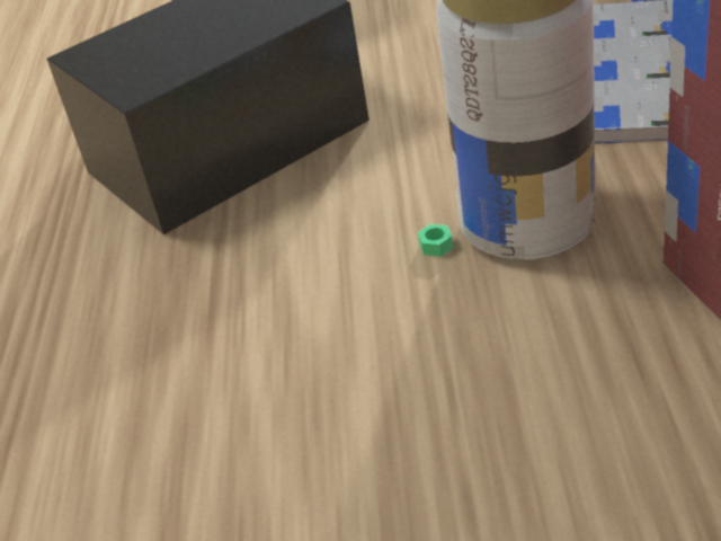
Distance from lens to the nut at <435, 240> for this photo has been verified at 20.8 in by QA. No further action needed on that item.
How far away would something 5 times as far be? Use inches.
104
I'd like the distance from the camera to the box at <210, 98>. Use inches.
21.9
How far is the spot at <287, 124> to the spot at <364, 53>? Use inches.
4.7
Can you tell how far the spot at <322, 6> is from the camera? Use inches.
23
